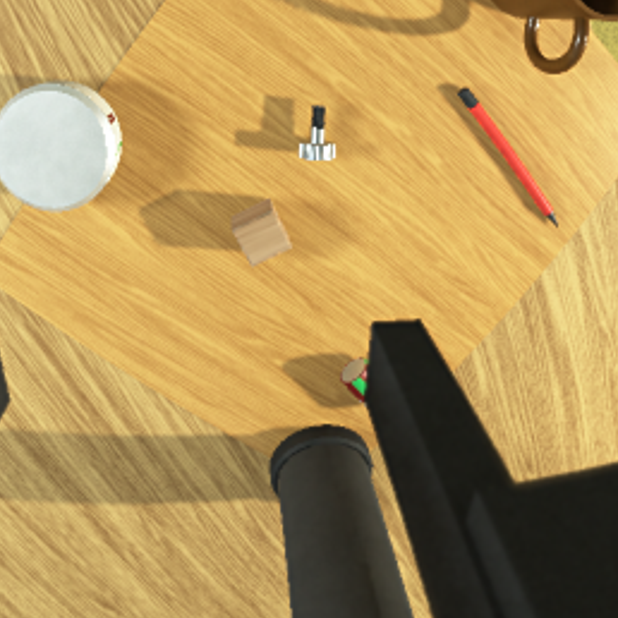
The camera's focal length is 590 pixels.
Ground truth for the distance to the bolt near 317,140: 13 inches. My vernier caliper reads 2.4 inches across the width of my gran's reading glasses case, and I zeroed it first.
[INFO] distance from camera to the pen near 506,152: 14 inches
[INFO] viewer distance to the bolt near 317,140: 13 inches
